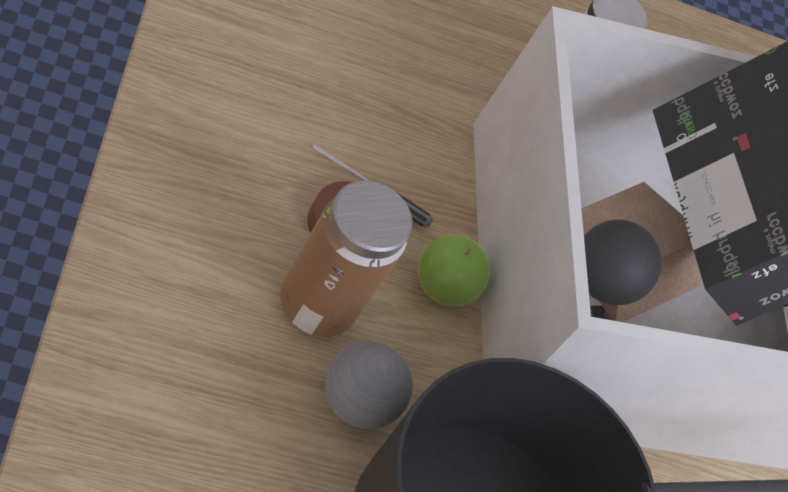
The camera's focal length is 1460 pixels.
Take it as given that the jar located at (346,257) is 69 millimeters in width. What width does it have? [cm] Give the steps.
Real span = 6.9 cm, as given
No estimate is needed, so the answer is 6.9 cm.
